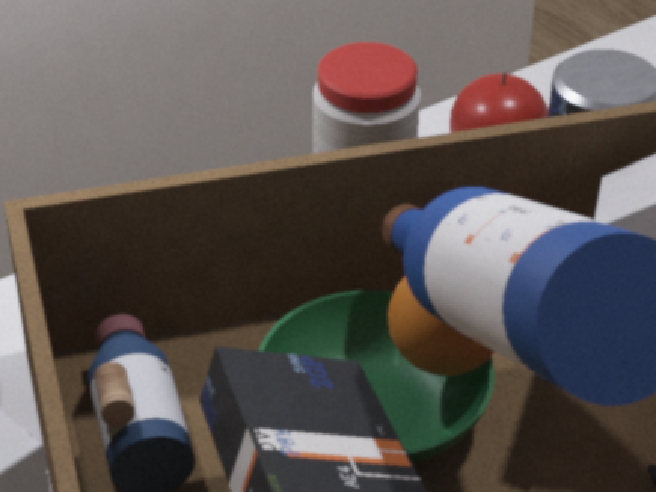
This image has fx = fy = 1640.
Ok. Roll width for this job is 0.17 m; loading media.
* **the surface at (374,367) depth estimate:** 1.02 m
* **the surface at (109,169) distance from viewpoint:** 1.37 m
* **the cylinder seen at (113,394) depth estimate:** 0.905 m
